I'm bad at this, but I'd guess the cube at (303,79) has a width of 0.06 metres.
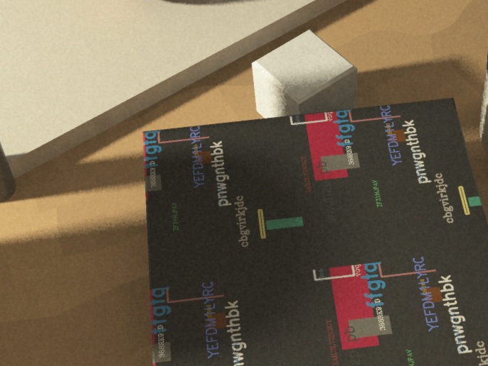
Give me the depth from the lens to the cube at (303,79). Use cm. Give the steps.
Physical size ≈ 4.7 cm
Edge pixels: (253, 77), (355, 66)
Apparent size = √((355 - 253)² + (77 - 66)²) = 103 px
Focal length ≈ 1140 px
Distance from the camera = focal length · physical size / apparent size = 1140 · 4.7 / 103 = 52.0 cm
